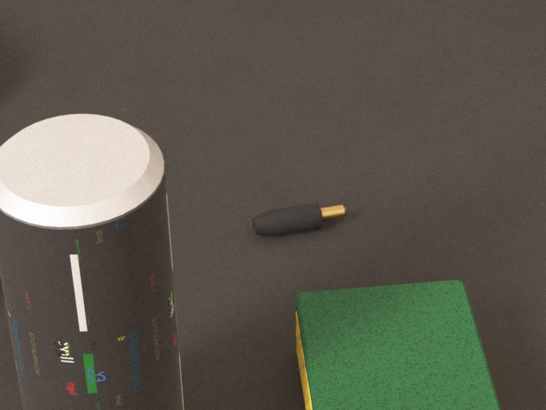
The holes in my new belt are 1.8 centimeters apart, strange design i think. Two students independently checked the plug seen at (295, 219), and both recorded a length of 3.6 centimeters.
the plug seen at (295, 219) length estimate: 3.6 centimeters
